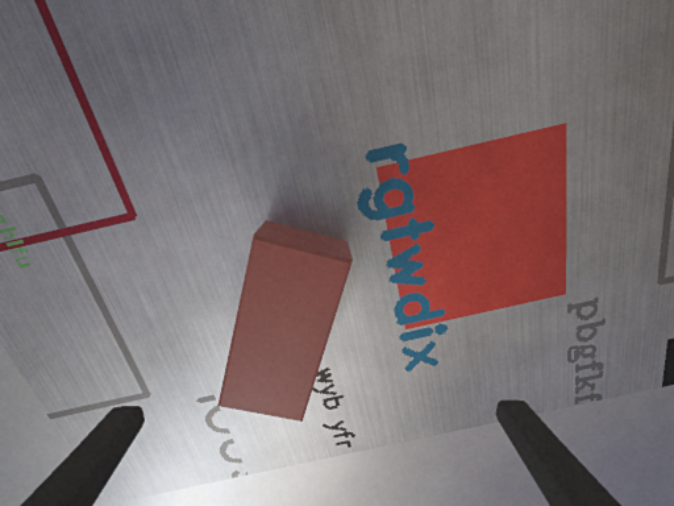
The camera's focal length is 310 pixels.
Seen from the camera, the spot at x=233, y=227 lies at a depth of 5.5 inches.
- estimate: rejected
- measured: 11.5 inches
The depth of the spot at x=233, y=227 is 11.5 inches.
